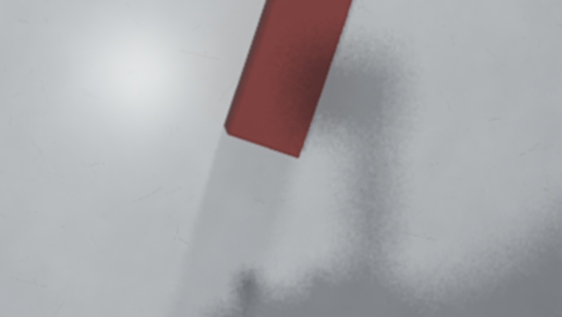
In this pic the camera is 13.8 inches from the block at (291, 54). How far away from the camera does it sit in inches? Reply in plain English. The camera is 13.8 inches from the block at (291, 54).
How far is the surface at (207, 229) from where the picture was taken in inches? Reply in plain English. It's 17.1 inches away.
